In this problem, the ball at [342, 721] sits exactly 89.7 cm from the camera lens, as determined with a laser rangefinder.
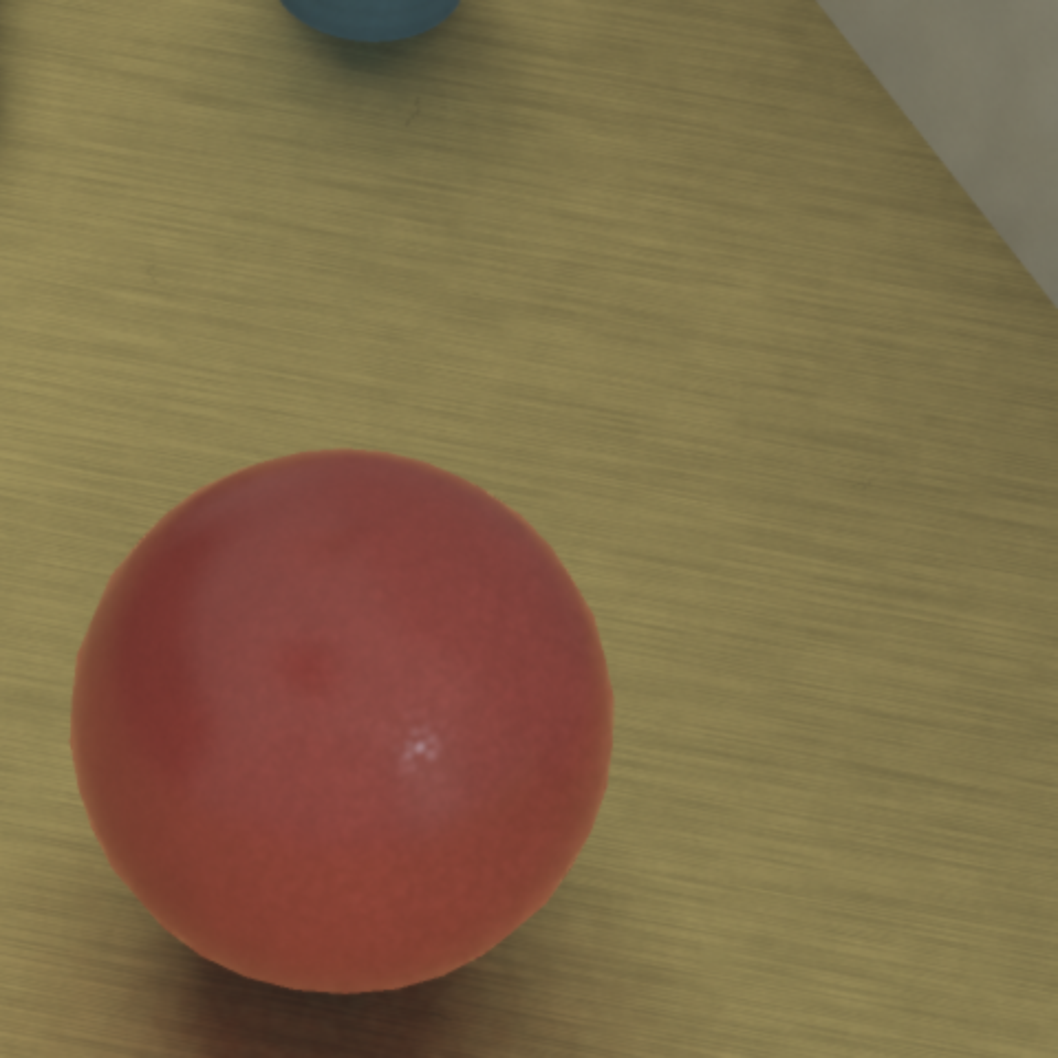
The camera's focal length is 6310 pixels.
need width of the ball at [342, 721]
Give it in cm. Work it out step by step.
Depth ≈ 89.7 cm (your figure)
Opposite edges: (150, 913), (534, 530)
Apparent span = √((534 - 150)² + (913 - 530)²) = 542 px
Real span = depth · apparent span / focal length = 89.7 · 542 / 6310 = 7.7 cm
